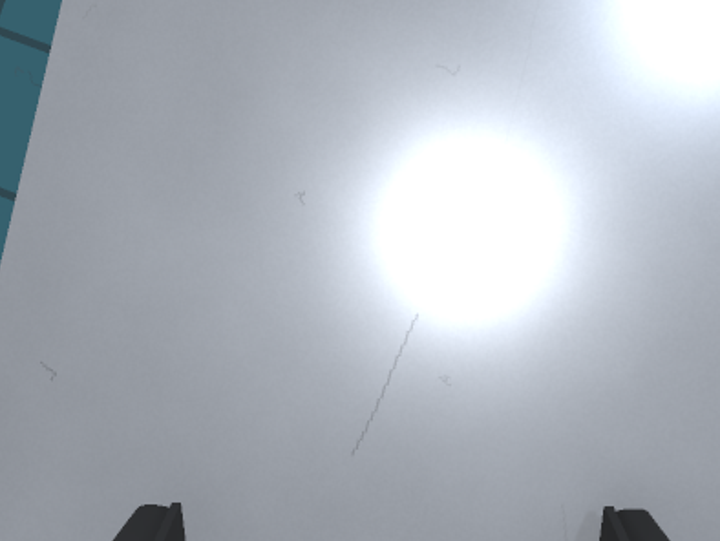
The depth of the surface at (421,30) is 14.4 centimeters.
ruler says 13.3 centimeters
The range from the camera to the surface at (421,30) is 13.3 centimeters.
